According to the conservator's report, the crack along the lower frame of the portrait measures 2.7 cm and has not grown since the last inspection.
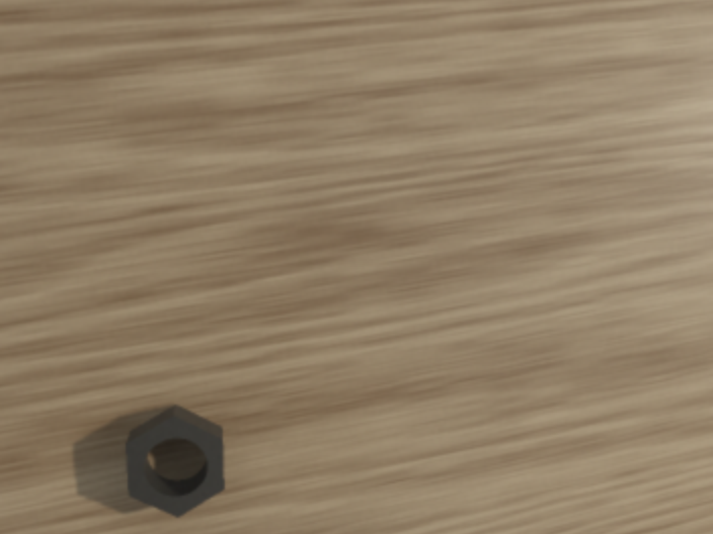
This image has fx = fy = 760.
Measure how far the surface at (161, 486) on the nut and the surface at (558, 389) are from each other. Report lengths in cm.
6.3 cm
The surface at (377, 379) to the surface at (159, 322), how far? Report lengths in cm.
3.3 cm
